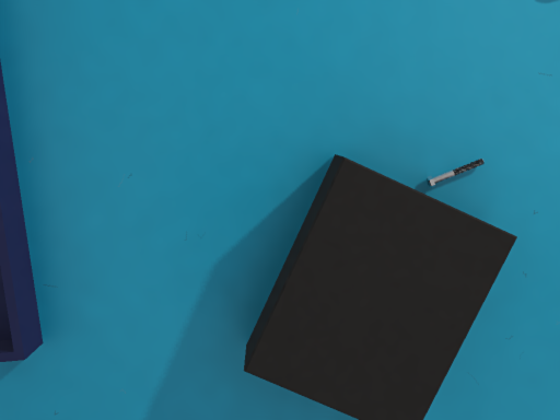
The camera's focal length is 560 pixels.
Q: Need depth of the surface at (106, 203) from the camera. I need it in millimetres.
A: 250 millimeters.
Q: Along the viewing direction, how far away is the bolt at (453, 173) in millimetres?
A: 248 millimeters.
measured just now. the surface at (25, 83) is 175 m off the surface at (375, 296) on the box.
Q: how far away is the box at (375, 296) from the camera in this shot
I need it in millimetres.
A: 227 millimeters.
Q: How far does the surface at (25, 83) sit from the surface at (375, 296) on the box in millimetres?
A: That 175 m doesn't fit this picture. I'd estimate 175 millimeters.
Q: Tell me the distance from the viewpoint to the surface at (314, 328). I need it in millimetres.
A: 228 millimeters.
